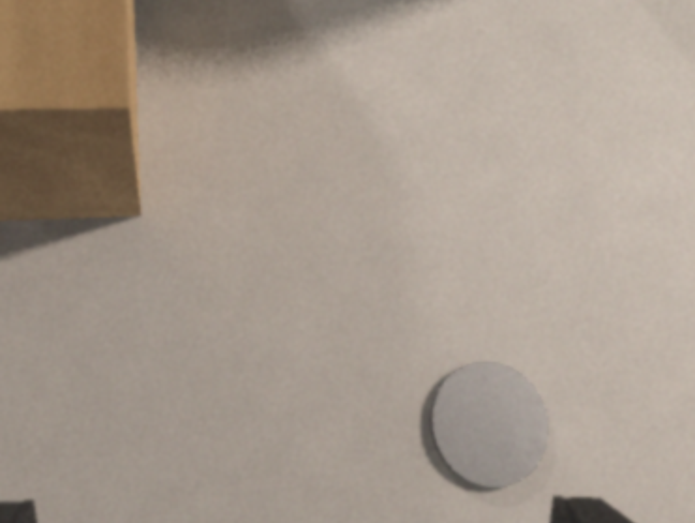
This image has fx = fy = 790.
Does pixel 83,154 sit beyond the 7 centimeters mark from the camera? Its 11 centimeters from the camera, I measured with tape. Yes.
